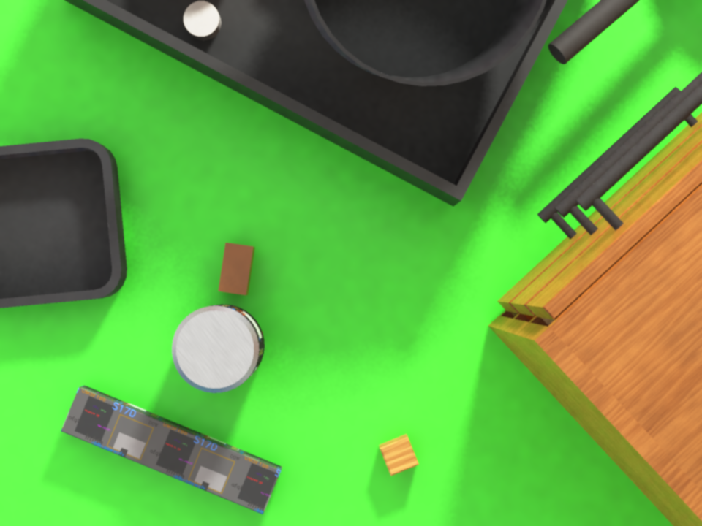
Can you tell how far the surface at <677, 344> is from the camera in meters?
1.2 m
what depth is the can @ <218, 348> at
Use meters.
1.6 m
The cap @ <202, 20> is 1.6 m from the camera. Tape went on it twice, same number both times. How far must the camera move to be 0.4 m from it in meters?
1.2 m
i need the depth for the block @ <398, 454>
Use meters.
1.6 m
